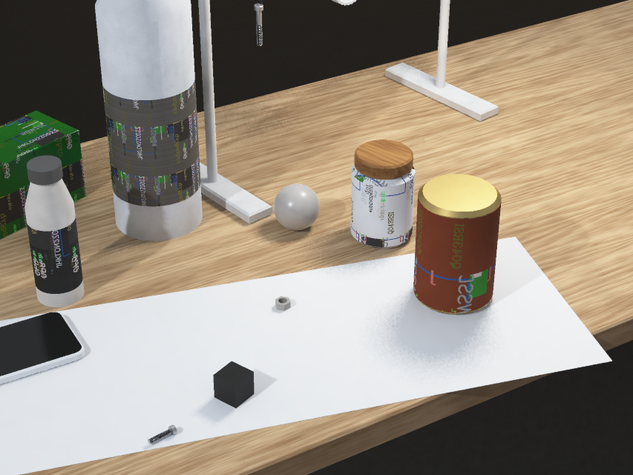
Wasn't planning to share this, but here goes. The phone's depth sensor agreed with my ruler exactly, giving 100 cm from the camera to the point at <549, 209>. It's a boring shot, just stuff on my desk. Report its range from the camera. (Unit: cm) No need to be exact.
100 cm
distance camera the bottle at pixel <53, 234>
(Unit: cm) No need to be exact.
86 cm
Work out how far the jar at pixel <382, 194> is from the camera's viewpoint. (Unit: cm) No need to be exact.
92 cm
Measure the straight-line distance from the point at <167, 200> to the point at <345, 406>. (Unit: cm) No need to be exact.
23 cm
